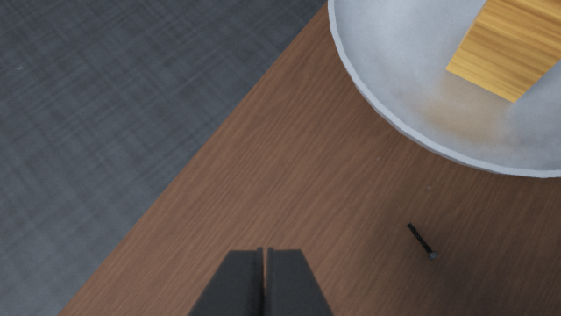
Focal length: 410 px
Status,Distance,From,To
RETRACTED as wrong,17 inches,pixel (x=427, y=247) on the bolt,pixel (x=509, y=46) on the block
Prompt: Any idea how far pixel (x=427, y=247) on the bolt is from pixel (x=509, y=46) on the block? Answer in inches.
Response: 4.1 inches.

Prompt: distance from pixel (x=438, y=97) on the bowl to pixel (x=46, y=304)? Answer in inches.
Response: 8.8 inches.

